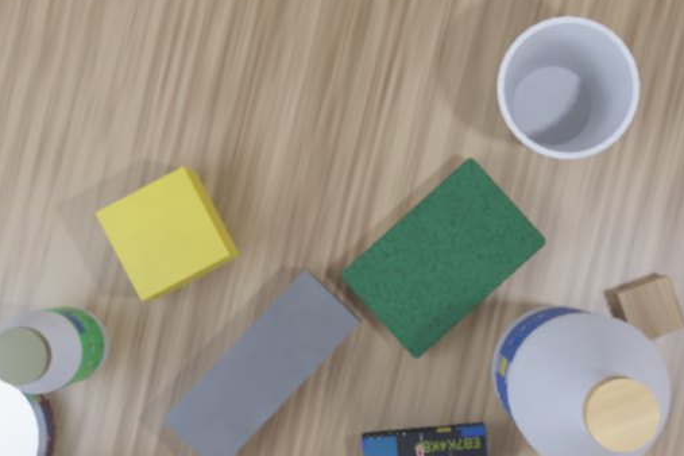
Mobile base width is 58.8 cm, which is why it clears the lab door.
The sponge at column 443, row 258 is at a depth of 94.2 cm.
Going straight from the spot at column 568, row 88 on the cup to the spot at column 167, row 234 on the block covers 24.9 cm.
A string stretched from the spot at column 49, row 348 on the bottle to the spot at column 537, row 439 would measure 25.8 cm.
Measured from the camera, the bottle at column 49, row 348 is 84.8 cm away.
